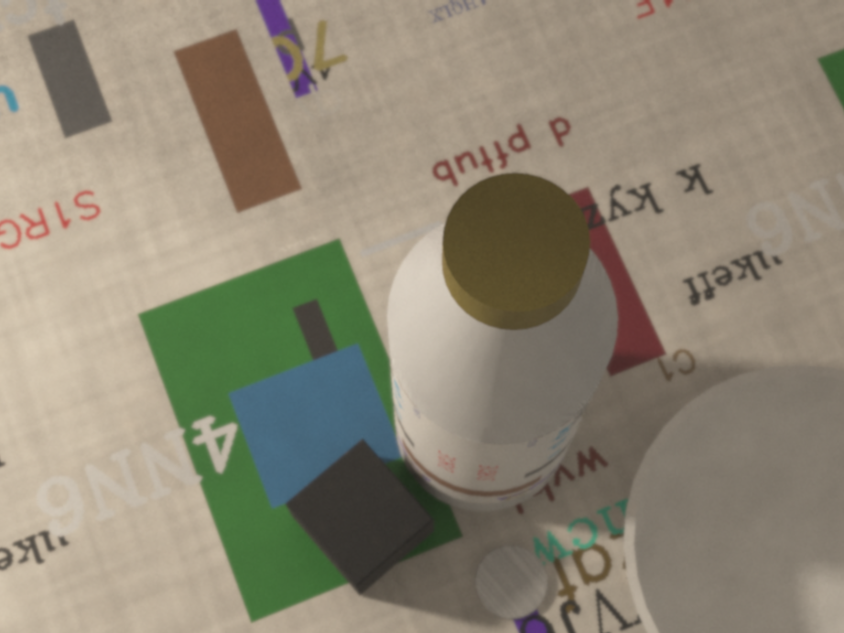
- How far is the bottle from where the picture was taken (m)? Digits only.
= 0.304
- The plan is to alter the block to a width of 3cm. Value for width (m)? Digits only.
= 0.031
